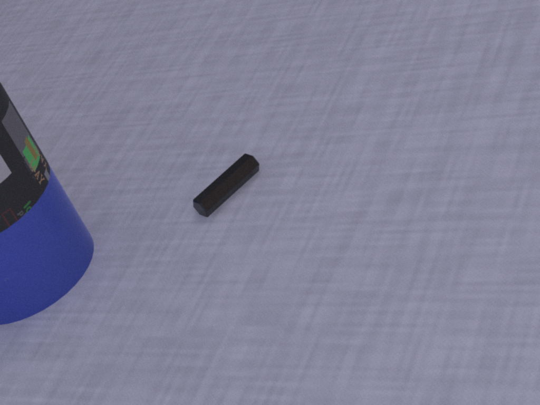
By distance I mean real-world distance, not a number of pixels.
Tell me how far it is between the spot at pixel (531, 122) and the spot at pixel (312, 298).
around 110 mm
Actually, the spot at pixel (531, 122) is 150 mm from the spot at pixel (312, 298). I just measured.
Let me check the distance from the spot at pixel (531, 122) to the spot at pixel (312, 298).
150 mm
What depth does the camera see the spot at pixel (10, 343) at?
around 618 mm
